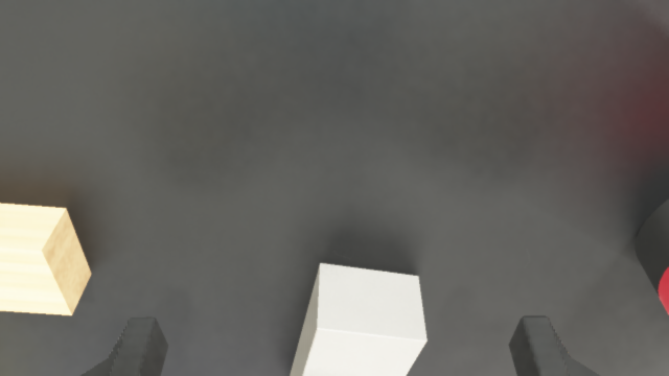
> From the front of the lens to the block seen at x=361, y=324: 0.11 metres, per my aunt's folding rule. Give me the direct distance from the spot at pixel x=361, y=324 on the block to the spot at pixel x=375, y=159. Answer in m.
0.04 metres
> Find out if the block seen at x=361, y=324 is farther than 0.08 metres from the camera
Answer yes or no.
Yes
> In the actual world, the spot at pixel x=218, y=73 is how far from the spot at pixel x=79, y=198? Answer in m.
0.05 metres
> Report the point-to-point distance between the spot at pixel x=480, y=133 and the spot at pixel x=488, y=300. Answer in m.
0.06 metres
